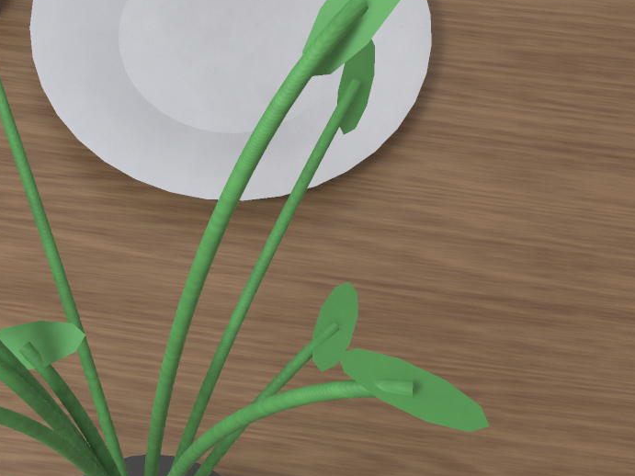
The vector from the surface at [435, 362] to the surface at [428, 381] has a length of 33.8 centimeters.
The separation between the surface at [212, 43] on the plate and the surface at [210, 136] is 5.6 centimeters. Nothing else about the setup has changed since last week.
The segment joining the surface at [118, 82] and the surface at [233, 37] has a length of 6.6 centimeters.
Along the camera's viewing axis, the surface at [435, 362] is 62.5 centimeters out.
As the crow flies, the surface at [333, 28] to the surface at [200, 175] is 38.9 centimeters.
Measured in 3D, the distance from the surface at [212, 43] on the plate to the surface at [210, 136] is 5.6 centimeters.
